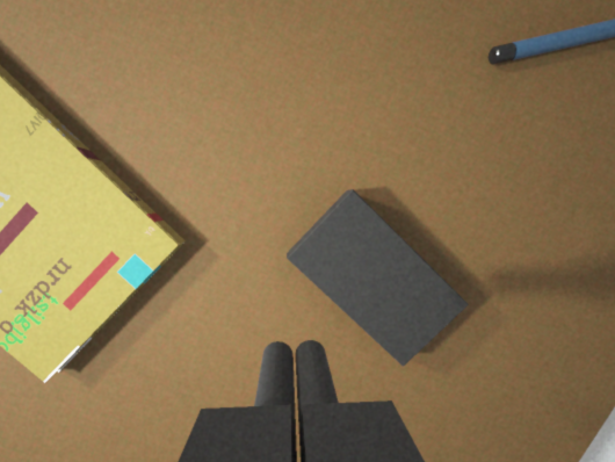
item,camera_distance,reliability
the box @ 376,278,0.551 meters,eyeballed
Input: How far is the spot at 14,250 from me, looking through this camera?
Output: 0.211 meters
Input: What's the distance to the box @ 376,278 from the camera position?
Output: 0.224 meters
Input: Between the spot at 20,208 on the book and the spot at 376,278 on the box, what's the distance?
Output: 0.253 meters
